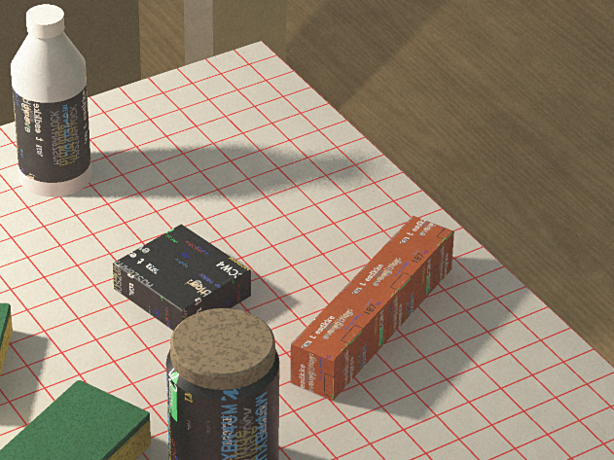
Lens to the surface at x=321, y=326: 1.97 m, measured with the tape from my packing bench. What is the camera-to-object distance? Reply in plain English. The surface at x=321, y=326 sits 1.97 m from the camera.
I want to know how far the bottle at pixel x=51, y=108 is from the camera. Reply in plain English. Measured from the camera, the bottle at pixel x=51, y=108 is 2.12 m away.
